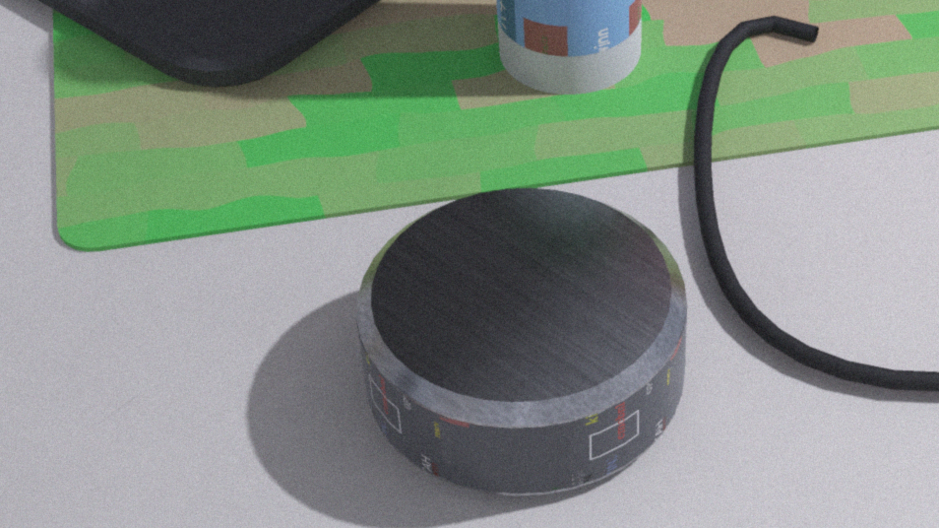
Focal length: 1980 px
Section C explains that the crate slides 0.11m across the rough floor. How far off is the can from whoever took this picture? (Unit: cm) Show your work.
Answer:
True size ≈ 8.2 cm
Endpoints: (359, 341), (685, 341)
Size in the image = 685 - 359 = 326 px
Depth = focal length × true size / size in the image = 1980 × 8.2 / 326 = 49.8 cm
